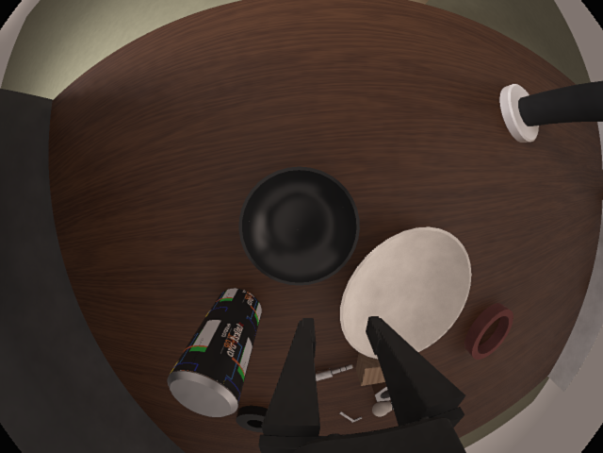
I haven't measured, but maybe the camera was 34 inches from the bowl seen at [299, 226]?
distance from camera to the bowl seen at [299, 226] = 8.6 inches
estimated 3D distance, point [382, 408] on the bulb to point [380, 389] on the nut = 2.3 inches
